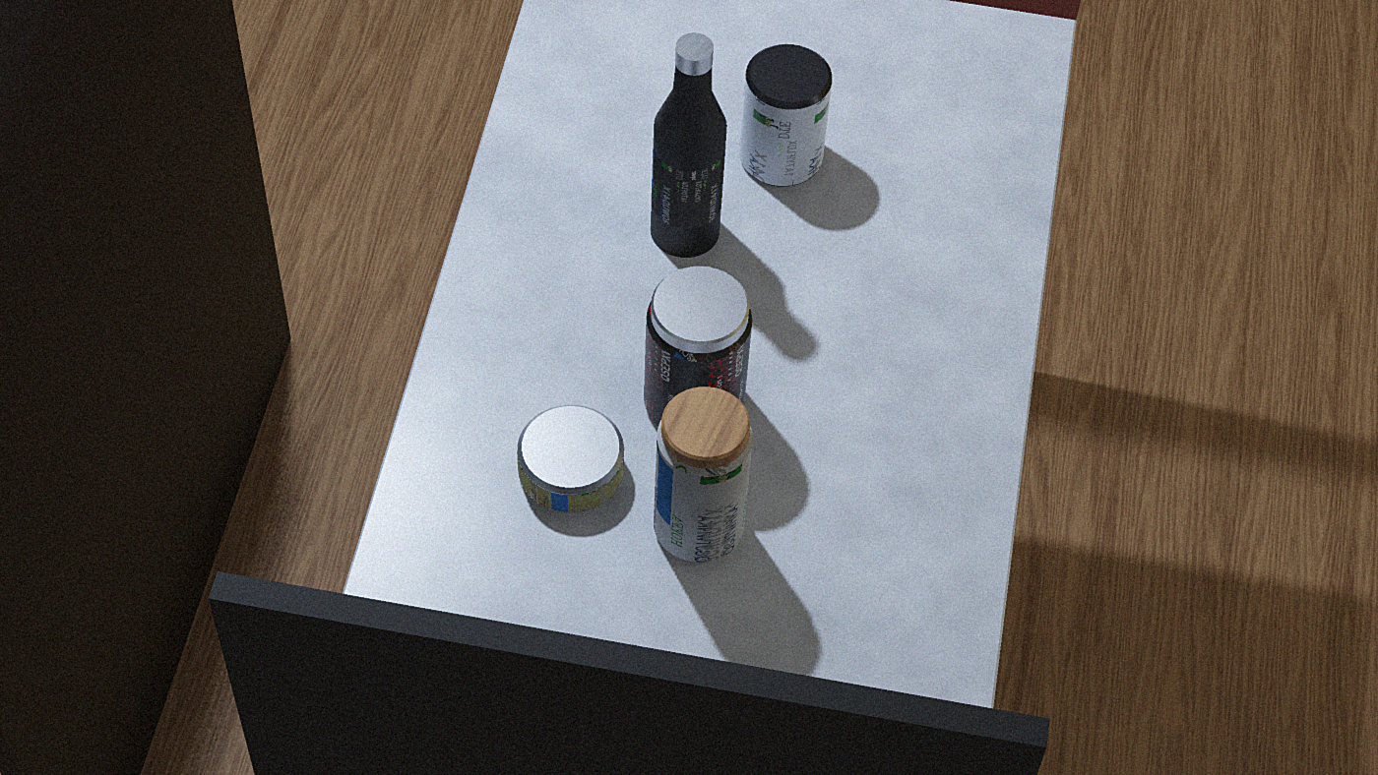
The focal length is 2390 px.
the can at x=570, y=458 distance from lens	6.2 ft.
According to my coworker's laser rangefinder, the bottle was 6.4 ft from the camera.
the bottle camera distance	6.4 ft.
